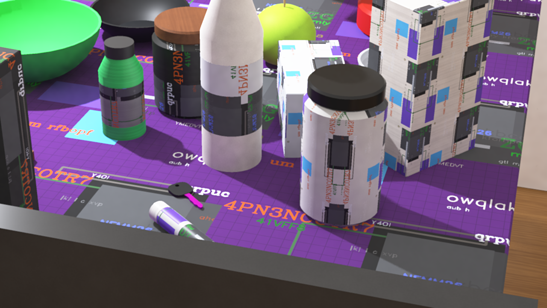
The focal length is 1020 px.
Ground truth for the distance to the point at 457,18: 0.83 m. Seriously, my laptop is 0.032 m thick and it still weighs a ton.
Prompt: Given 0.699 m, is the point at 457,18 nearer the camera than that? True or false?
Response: false

